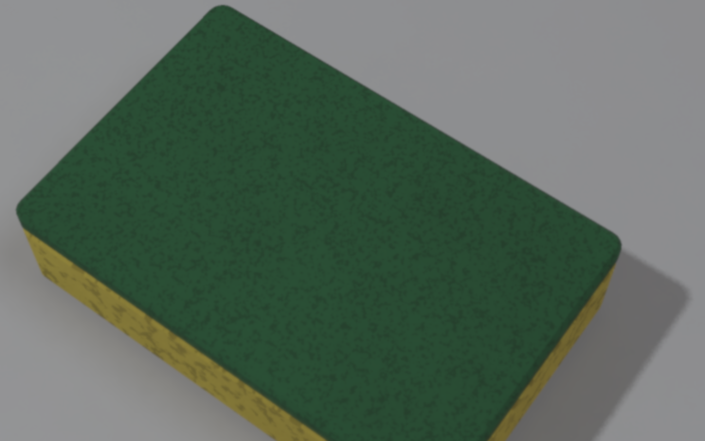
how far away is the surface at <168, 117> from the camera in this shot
297 mm
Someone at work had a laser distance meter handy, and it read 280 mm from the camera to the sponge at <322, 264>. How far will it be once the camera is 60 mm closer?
220 mm
